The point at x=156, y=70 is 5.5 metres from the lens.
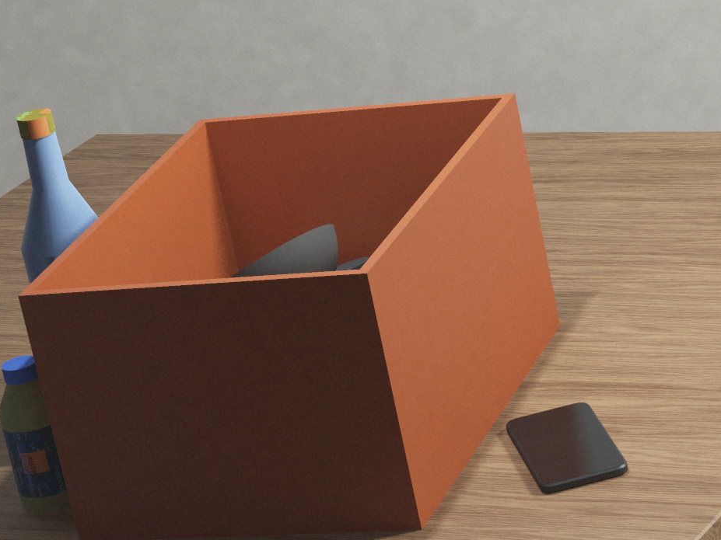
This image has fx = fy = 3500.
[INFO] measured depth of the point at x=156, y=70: 5.5 metres.
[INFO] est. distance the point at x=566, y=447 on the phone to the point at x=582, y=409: 0.07 metres.
